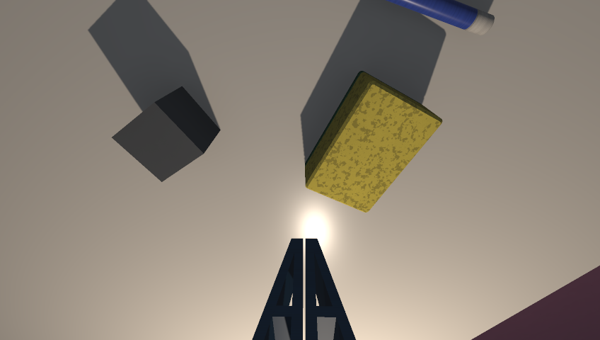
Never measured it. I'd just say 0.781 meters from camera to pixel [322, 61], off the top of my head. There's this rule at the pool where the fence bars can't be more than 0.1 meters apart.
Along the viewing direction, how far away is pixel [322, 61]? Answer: 0.201 meters
